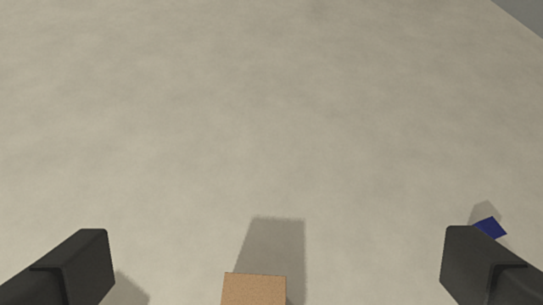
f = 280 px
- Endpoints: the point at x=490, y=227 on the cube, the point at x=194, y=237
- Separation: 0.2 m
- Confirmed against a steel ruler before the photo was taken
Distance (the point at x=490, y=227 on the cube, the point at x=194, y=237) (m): 0.2
